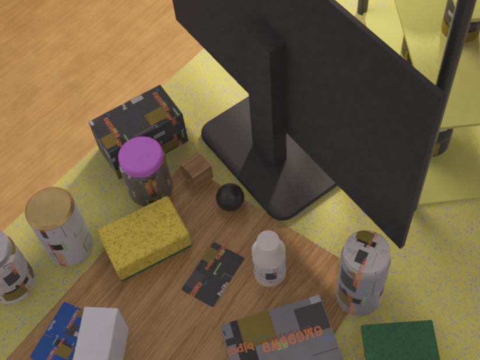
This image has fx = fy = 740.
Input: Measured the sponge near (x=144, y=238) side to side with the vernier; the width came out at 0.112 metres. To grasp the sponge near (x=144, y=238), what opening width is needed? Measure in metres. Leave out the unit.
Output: 0.112
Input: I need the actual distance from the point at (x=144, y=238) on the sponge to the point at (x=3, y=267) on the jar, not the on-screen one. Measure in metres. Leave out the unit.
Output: 0.19
